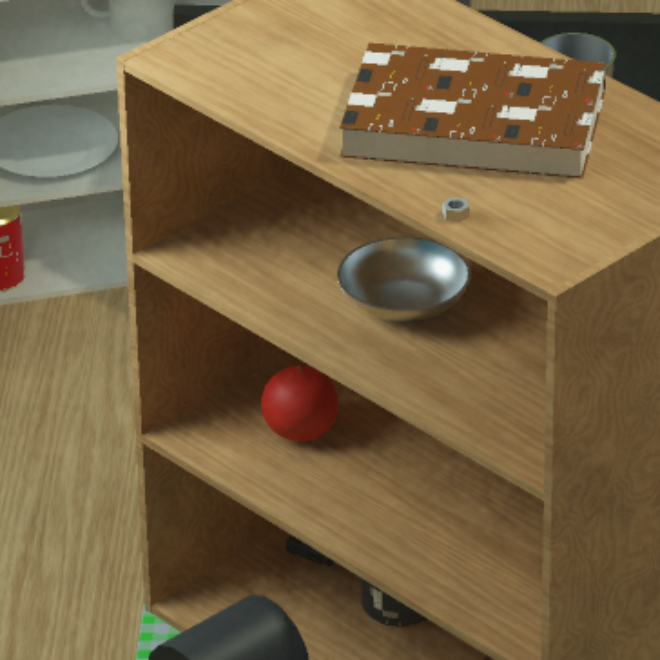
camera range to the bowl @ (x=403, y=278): 3.69 m
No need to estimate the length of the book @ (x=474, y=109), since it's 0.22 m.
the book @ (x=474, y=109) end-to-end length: 0.22 m
